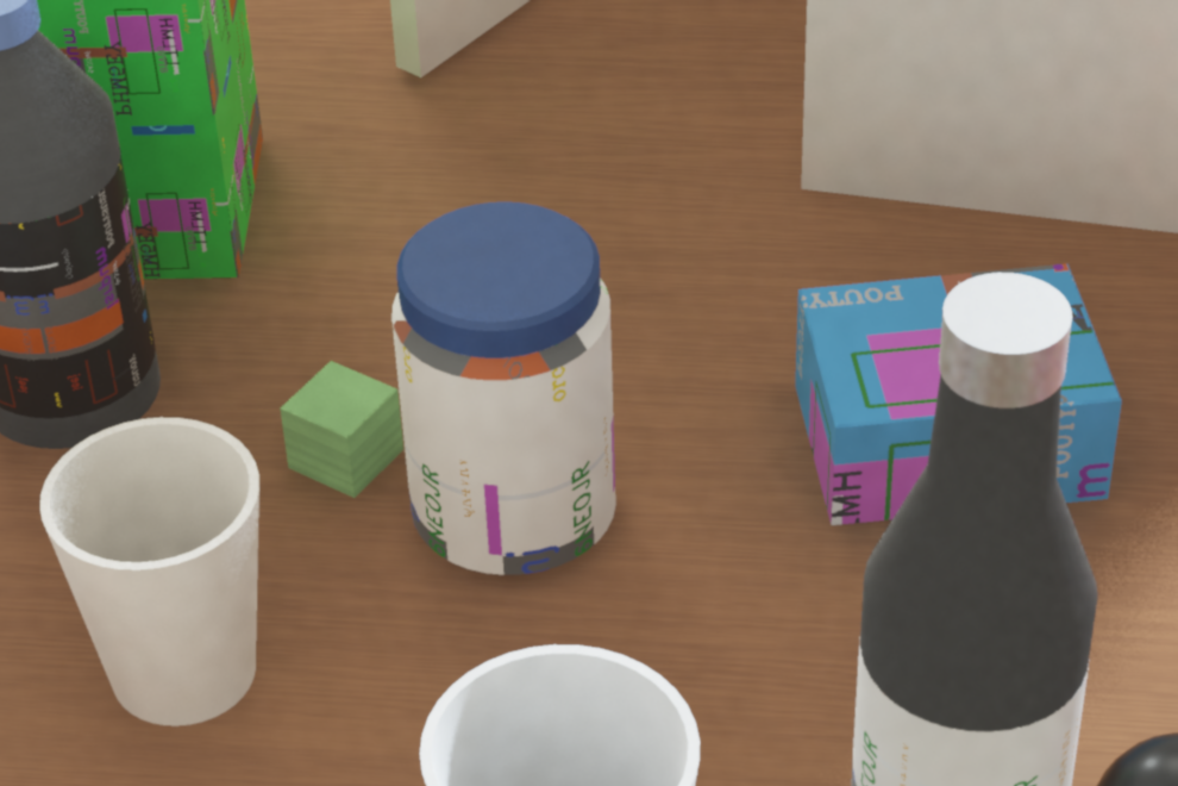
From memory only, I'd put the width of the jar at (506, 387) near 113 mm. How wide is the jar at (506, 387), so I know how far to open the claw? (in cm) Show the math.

Distance ≈ 87.1 cm
Opposite edges: (400, 394), (611, 381)
Span in the image = sqrt((611 - 400)^2 + (394 - 381)^2) = 211 px
Focal length ≈ 2680 px
Real span = distance * span in the image / focal length = 87.1 * 211 / 2680 = 6.9 cm
